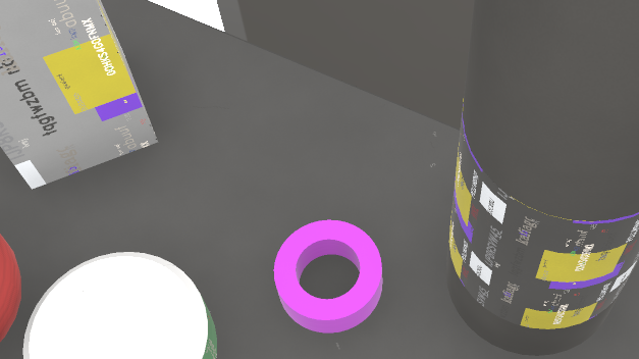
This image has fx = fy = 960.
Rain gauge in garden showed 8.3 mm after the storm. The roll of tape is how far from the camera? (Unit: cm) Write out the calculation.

Physical size ≈ 5.3 cm
Edge pixels: (274, 276), (381, 276)
Size in pixels = 381 - 274 = 107 px
Depth = focal length · physical size / size in pixels = 960 · 5.3 / 107 = 47.6 cm
